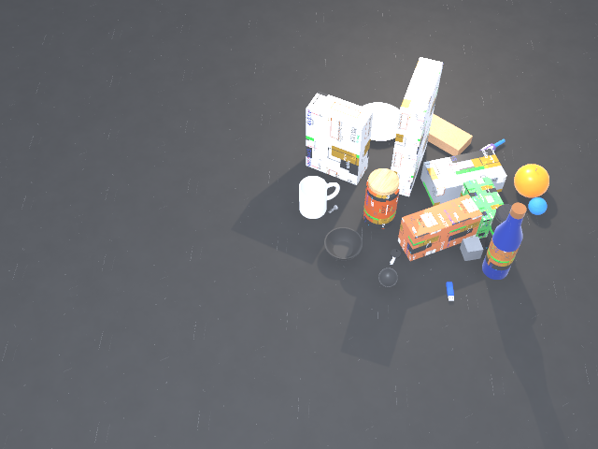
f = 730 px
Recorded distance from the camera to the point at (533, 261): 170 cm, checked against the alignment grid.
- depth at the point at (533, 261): 170 cm.
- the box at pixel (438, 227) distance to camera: 164 cm.
